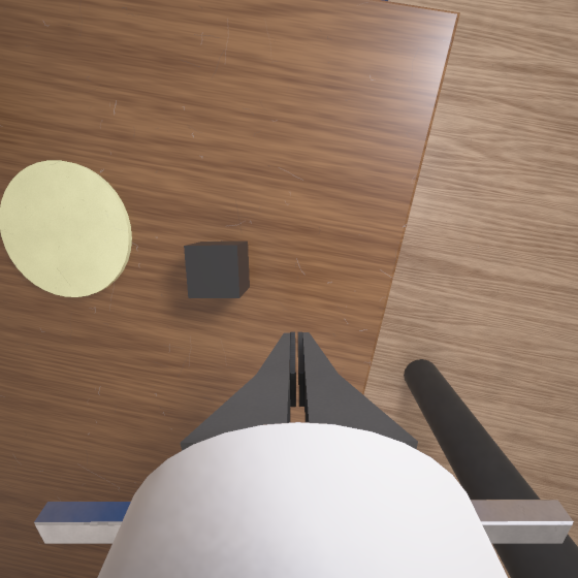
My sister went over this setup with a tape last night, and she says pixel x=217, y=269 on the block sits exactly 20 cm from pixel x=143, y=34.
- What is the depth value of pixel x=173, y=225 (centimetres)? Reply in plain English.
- Depth: 30.5cm.
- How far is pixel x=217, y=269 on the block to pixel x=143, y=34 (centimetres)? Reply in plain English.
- It comes to 20cm.
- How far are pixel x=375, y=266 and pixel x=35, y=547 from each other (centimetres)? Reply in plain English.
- 50.8cm
